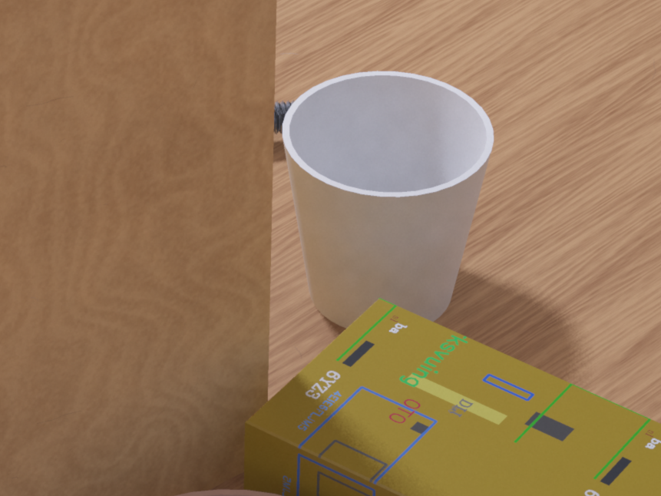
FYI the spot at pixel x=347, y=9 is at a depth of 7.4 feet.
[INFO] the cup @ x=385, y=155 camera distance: 6.6 feet
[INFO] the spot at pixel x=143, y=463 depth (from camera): 6 feet
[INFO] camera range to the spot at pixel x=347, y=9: 7.4 feet
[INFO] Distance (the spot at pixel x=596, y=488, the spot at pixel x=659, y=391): 0.6 feet
